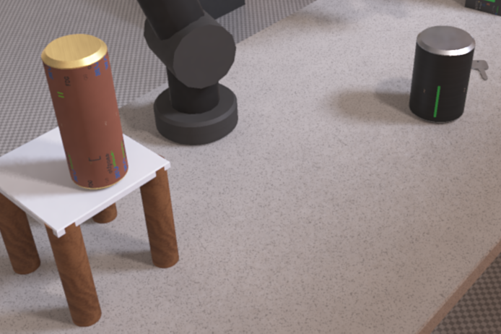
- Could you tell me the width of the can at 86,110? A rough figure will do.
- ~5 cm
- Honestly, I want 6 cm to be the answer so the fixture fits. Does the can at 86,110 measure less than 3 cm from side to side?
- No
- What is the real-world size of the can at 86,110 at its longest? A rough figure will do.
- ~14 cm
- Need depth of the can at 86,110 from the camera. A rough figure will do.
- ~60 cm
